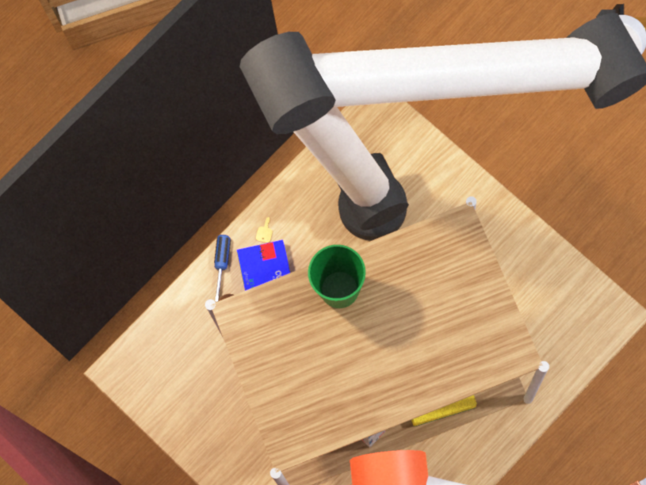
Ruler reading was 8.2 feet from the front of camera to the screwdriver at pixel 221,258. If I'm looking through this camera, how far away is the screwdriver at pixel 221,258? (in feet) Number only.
8.2

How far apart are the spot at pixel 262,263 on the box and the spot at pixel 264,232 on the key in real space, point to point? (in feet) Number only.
0.2

